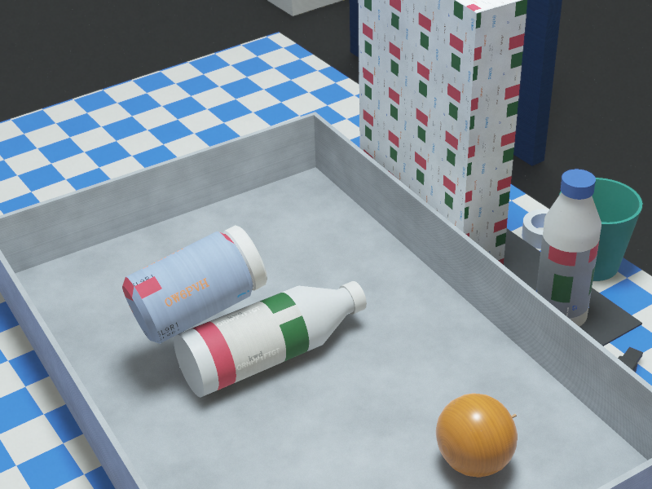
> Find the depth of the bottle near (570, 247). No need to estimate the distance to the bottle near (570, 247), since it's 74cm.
74cm
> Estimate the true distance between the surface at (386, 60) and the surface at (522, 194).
19.4cm
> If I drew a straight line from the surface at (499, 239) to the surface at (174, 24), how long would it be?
163.1cm
